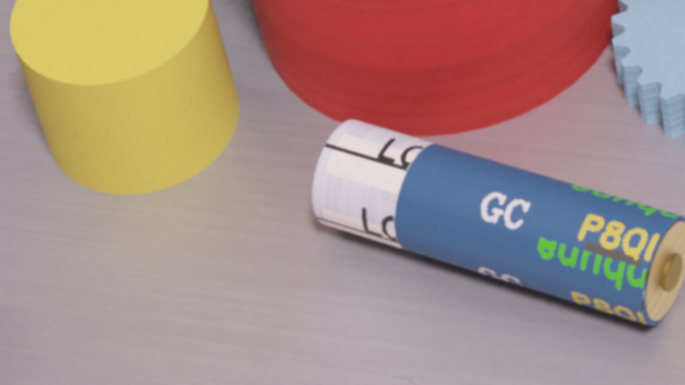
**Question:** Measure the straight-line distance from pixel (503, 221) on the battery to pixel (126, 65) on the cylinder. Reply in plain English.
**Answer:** approx 8.1cm

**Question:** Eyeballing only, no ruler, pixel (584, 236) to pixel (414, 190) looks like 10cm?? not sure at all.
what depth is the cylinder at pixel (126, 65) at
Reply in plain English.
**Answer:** The depth is 61.4cm.

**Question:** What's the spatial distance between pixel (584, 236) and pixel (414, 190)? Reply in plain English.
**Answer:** That's roughly 3.5cm.

